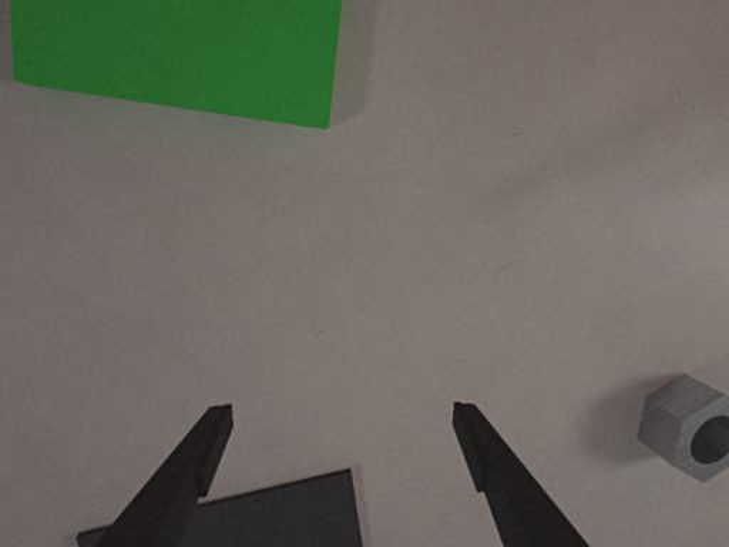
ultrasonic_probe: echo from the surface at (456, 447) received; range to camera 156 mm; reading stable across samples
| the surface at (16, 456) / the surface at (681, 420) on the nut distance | 211 mm |
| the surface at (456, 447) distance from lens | 156 mm |
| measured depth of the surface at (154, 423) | 133 mm |
